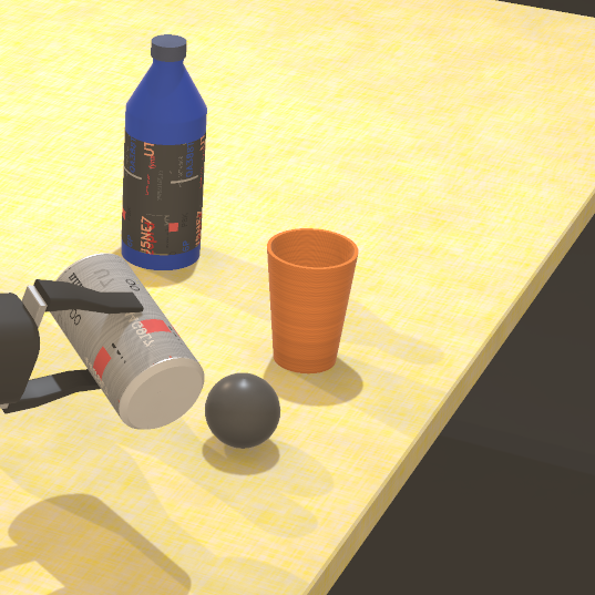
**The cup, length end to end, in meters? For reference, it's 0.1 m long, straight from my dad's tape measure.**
0.1 m

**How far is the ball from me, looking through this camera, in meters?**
1.5 m

